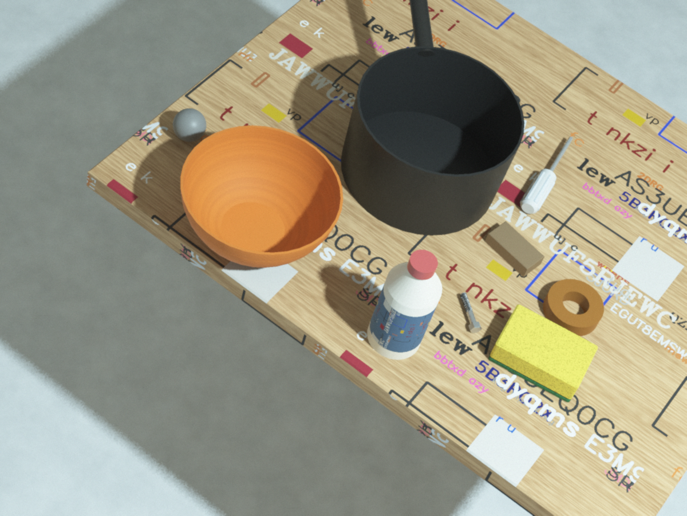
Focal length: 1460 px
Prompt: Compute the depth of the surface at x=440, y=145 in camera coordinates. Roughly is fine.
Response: 6 feet

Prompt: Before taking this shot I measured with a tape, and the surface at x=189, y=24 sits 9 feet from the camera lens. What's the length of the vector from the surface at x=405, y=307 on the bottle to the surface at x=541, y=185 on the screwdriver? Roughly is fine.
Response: 1 foot

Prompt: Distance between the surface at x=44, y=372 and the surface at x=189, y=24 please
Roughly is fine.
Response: 3 feet

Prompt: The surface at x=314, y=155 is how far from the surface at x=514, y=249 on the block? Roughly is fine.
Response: 1 foot

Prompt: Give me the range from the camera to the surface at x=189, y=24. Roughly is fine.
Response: 9 feet

